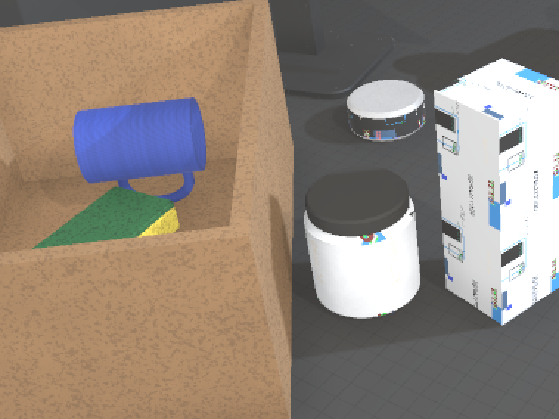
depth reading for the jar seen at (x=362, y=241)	27 inches
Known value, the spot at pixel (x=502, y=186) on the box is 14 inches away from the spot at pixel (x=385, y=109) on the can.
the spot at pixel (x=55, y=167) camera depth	41 inches
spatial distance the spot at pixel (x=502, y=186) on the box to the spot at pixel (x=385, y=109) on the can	14 inches
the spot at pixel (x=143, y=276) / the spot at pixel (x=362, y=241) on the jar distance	8 inches
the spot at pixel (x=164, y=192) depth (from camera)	39 inches
